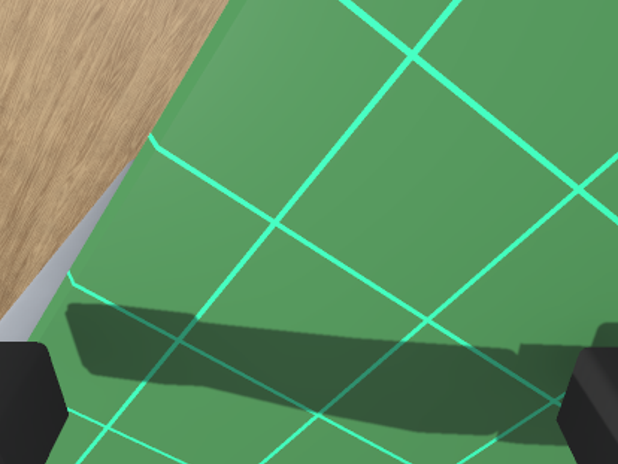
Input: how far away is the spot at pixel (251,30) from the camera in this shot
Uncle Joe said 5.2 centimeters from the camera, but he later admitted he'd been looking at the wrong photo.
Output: 7.1 centimeters
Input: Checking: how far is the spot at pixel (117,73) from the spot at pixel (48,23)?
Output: 10.9 centimeters
